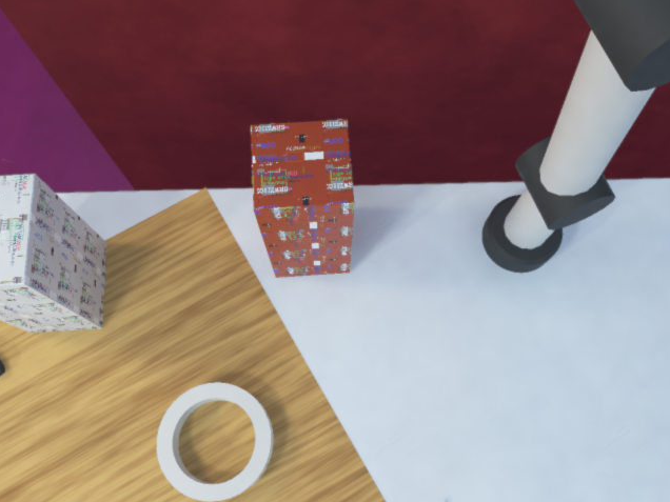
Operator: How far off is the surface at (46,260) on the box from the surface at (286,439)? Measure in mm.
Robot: about 269 millimeters
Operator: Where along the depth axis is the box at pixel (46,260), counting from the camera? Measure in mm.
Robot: about 531 millimeters
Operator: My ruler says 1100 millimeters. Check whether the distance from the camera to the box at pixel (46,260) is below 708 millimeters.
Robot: no
